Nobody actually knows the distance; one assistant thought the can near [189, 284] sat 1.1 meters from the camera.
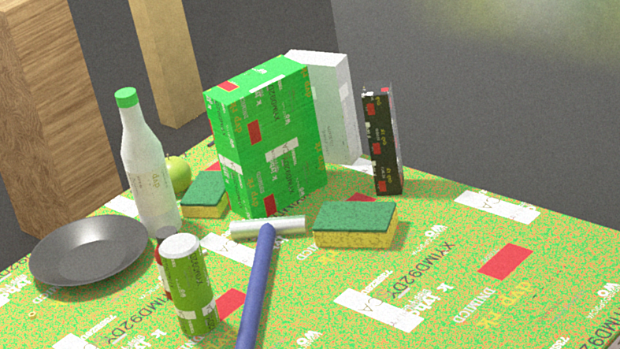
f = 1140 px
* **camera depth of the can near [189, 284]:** 1.44 meters
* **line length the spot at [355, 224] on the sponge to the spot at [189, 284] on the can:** 0.27 meters
